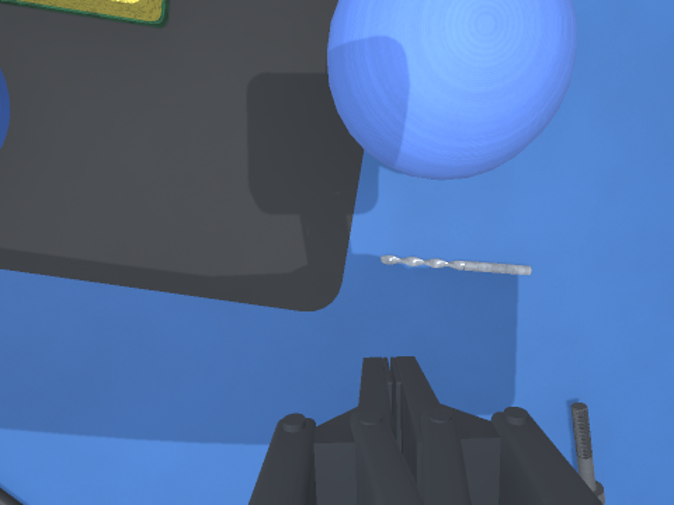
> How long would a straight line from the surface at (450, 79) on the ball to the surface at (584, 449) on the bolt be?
0.157 metres
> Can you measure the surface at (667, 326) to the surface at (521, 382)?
0.061 metres
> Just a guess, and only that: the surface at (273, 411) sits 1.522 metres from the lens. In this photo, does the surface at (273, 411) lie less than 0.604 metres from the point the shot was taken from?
yes
